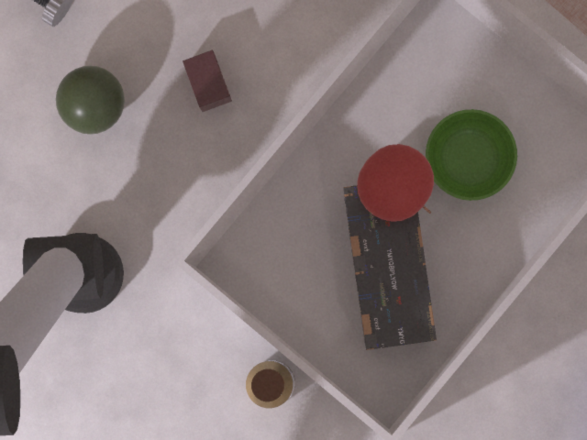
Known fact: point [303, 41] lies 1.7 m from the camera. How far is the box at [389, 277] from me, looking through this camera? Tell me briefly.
Seen from the camera, the box at [389, 277] lies at a depth of 1.61 m.
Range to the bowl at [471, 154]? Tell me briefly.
The distance from the camera to the bowl at [471, 154] is 1.68 m.
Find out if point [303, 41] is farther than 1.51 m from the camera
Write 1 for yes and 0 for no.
1
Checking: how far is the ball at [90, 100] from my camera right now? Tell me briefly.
The distance between the lens and the ball at [90, 100] is 1.63 m.
